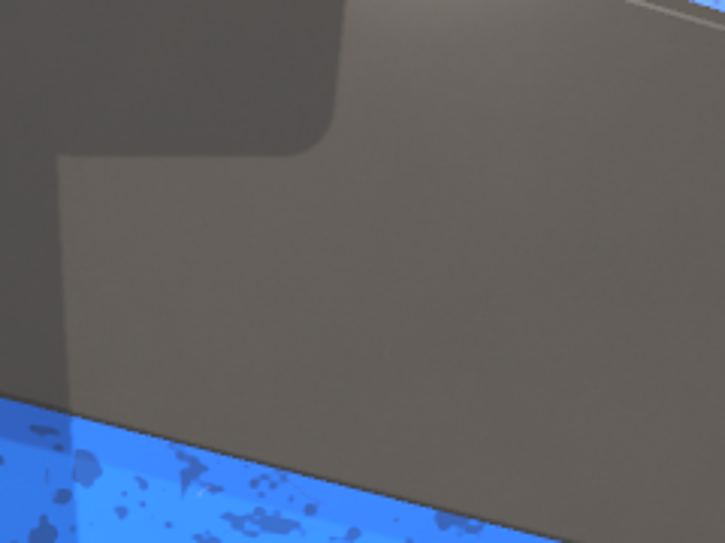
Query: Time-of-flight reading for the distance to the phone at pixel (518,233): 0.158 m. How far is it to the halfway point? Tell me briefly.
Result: That would be 0.079 m.
